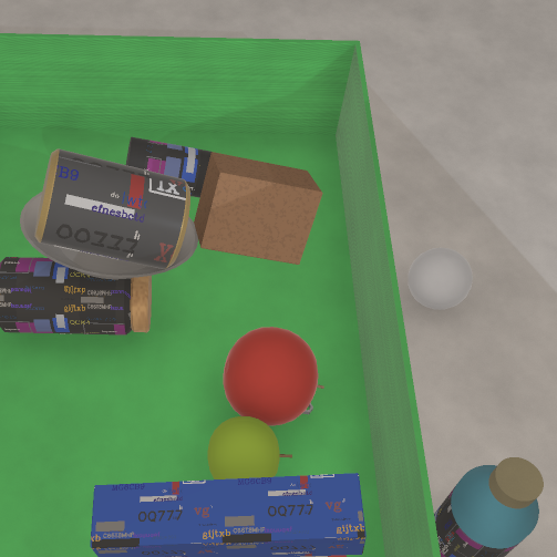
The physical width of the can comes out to 7.1 centimetres.
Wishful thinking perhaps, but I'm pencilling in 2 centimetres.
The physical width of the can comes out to 7.1 centimetres.
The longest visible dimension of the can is 11 centimetres.
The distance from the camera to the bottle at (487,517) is 51.4 centimetres.
